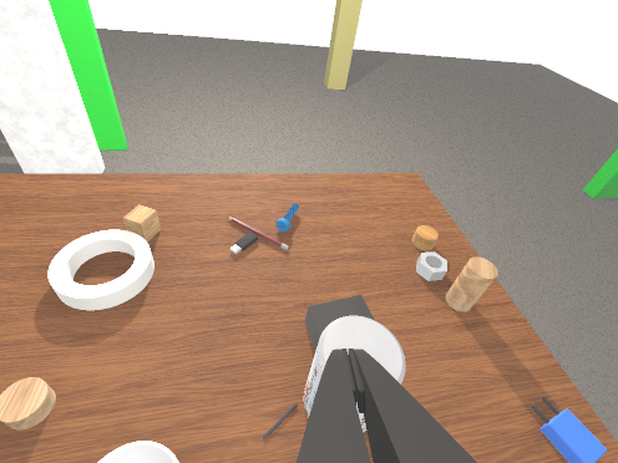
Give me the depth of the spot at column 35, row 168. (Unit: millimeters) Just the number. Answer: 1737
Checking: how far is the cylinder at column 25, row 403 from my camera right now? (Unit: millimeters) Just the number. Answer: 294
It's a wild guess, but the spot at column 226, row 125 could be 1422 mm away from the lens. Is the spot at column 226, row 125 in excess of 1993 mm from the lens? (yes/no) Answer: Yes
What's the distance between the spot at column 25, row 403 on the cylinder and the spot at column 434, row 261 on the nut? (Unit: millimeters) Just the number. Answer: 502
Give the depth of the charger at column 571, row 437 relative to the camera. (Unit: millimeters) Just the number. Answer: 335
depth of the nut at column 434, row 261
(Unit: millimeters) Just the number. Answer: 506
